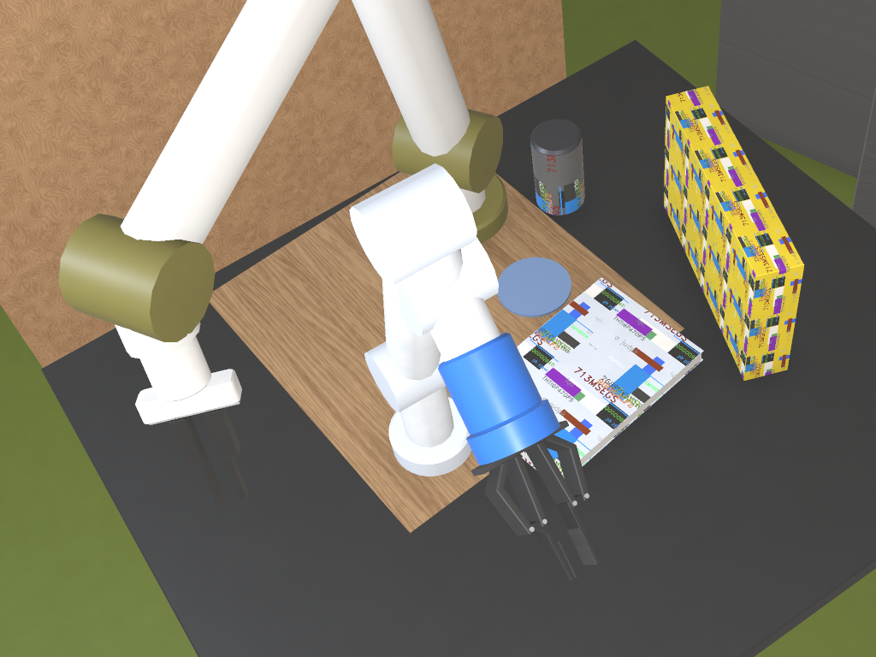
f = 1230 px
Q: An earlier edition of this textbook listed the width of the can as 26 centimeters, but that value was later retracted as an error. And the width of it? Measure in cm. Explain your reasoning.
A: Depth ≈ 159.5 cm
Edge pixels: (533, 169), (583, 165)
Apparent size = √((583 - 533)² + (169 - 165)²) = 50 px
True size = depth × apparent size / focal length = 159.5 × 50 / 1230 = 6.5 cm
